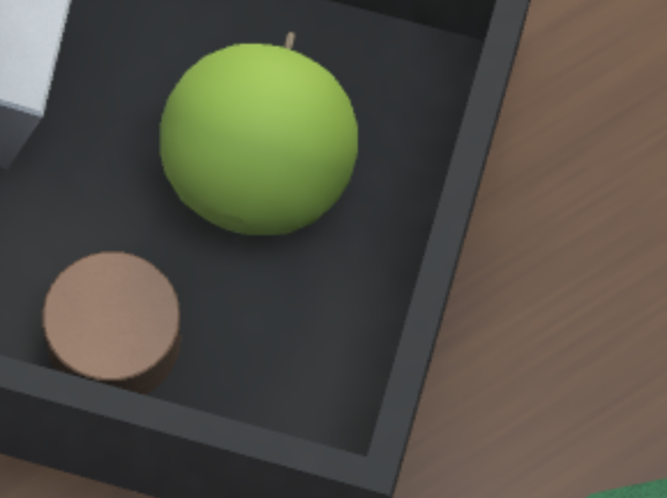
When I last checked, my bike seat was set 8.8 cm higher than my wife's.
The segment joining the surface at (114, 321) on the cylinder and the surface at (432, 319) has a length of 11.2 cm.
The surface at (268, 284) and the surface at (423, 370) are 10.1 cm apart.
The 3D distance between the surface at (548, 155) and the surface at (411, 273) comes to 6.6 cm.
